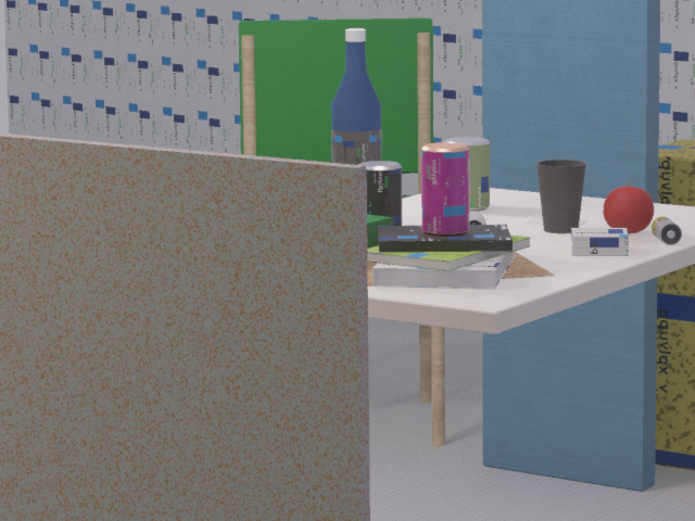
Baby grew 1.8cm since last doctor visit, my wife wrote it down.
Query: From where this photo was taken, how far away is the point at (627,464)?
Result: 496cm
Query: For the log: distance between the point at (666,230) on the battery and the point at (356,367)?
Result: 87cm
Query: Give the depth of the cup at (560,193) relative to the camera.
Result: 384cm
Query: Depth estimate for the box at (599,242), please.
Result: 367cm
